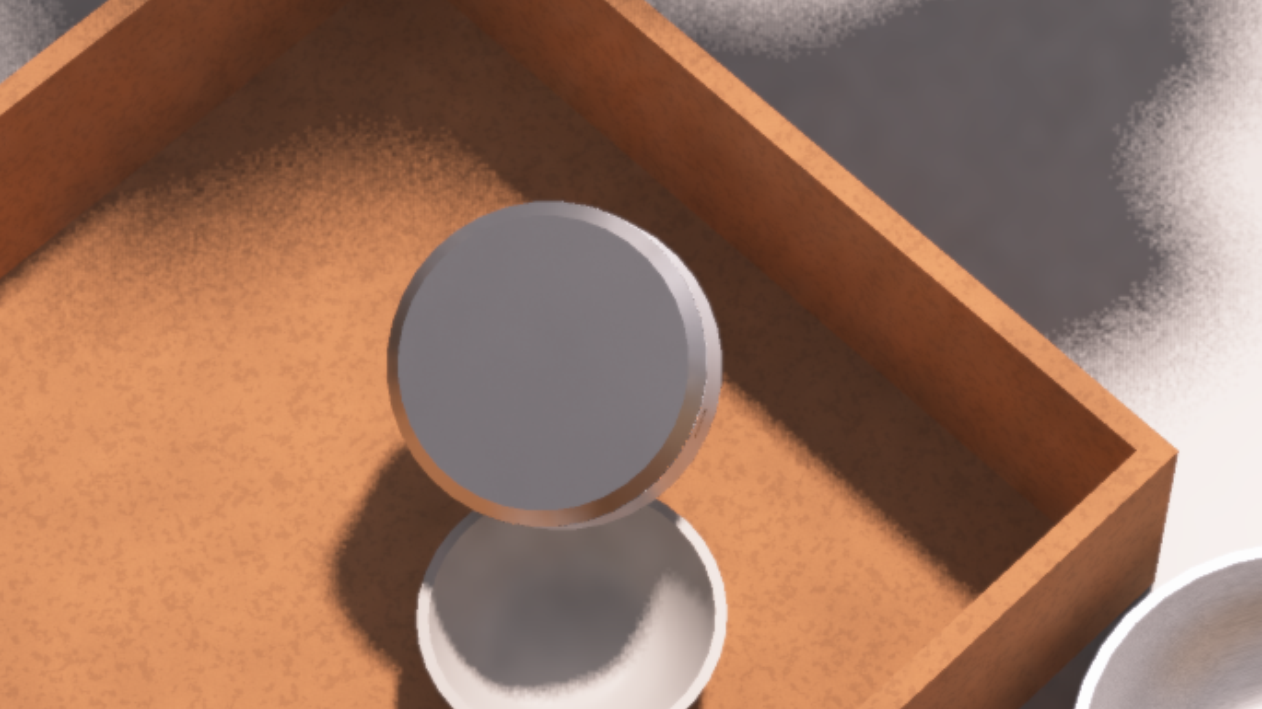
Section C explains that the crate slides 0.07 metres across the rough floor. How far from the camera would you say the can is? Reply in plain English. The distance from the camera to the can is 1.2 metres.
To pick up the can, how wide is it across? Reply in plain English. The width across the can works out to 0.09 metres.
